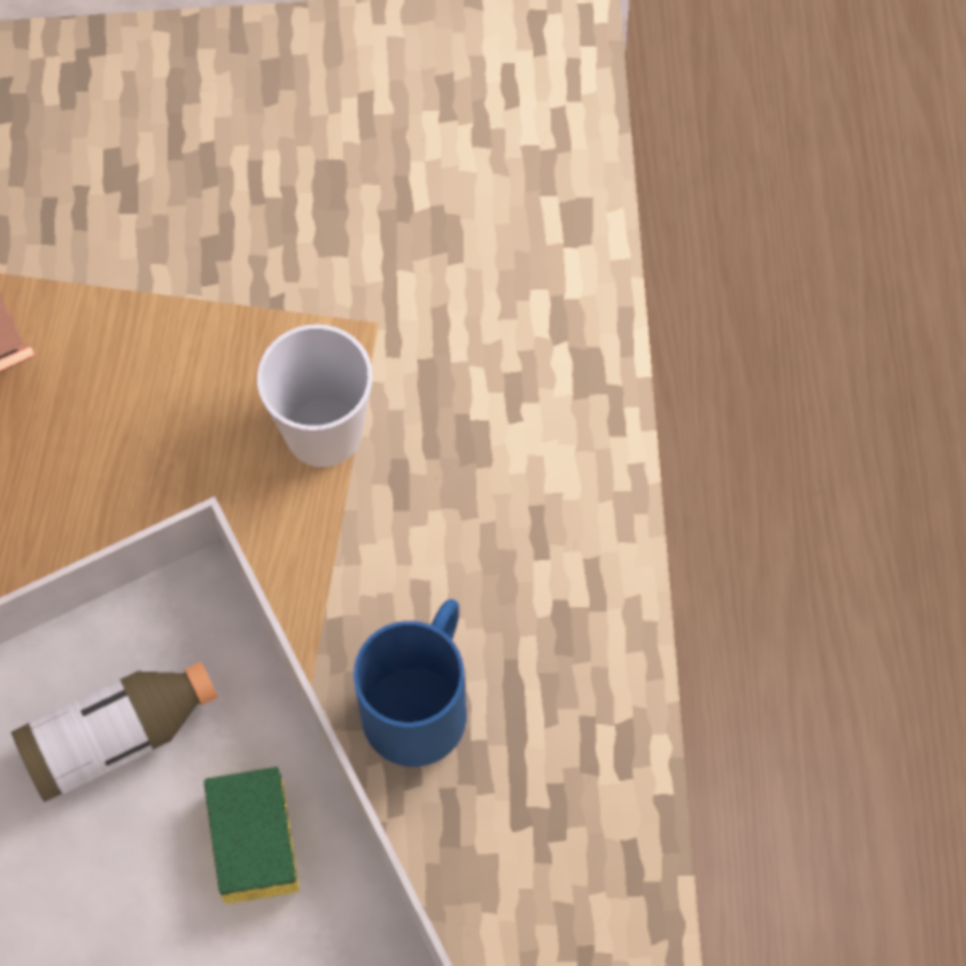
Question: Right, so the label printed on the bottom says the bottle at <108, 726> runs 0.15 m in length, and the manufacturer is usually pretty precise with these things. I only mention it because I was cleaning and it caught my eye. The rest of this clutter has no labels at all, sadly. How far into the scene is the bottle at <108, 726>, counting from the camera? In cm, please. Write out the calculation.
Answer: Physical size ≈ 15.0 cm, as given
Edges: (26, 767), (208, 679)
Size in the image = √((208 - 26)² + (767 - 679)²) = 202 px
Focal length ≈ 2540 px
Distance = focal length · physical size / size in the image = 2540 · 15.0 / 202 = 188.6 cm
